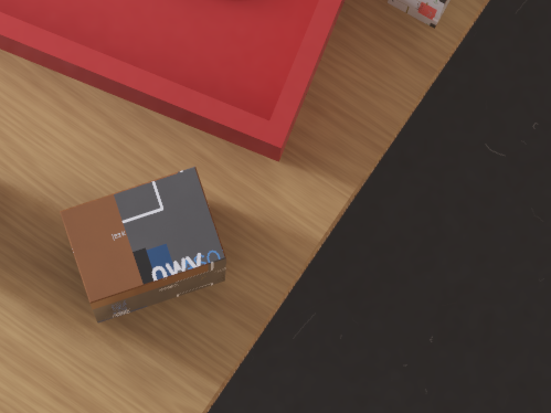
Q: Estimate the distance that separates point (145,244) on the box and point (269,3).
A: 25 cm
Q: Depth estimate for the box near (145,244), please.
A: 227 cm
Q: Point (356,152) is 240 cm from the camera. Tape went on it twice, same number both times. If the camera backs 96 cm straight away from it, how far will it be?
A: 336 cm
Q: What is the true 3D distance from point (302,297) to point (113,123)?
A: 82 cm
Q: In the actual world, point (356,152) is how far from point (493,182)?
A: 82 cm
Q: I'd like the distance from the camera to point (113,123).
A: 240 cm
